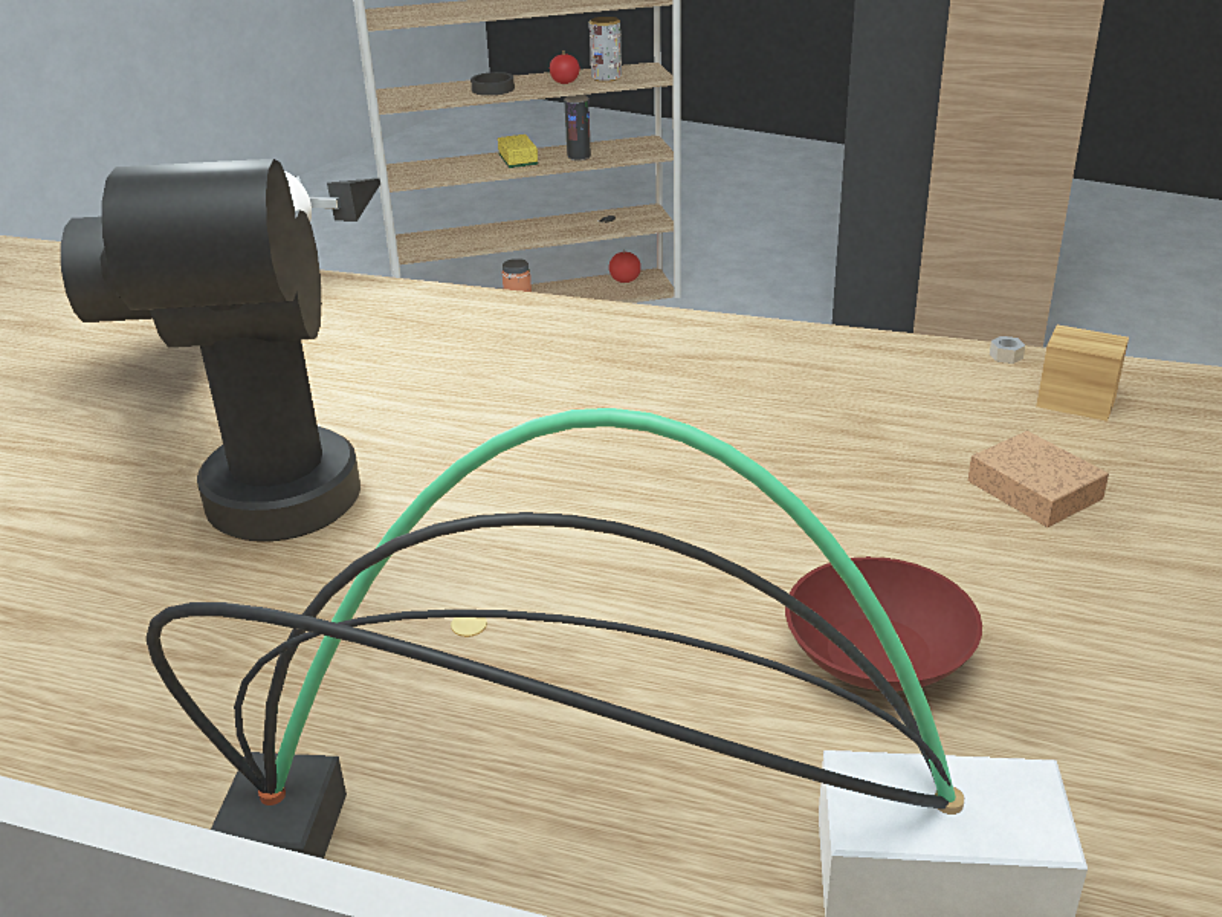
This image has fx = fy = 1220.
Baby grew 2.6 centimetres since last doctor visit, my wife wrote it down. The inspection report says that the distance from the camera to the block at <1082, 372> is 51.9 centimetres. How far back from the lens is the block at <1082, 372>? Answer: 51.9 centimetres
